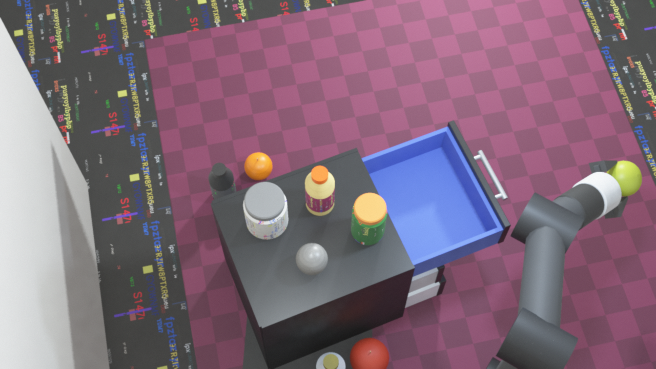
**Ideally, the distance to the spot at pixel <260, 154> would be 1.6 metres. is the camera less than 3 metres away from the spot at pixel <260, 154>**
Yes.

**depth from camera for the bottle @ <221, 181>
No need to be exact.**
2 metres.

